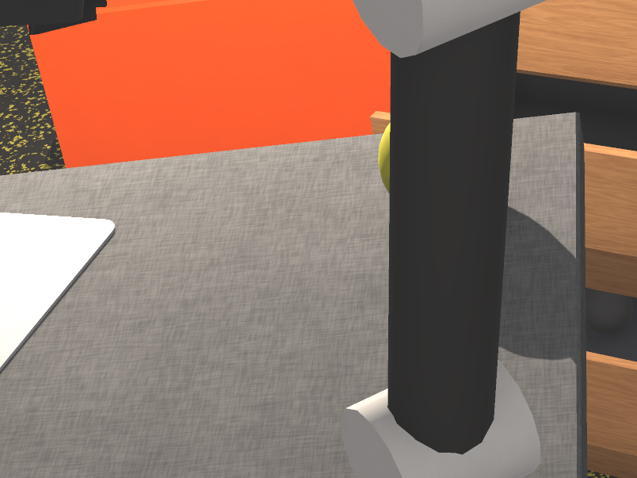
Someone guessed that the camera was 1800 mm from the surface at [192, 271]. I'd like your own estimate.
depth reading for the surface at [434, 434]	837 mm
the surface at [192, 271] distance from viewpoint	1257 mm
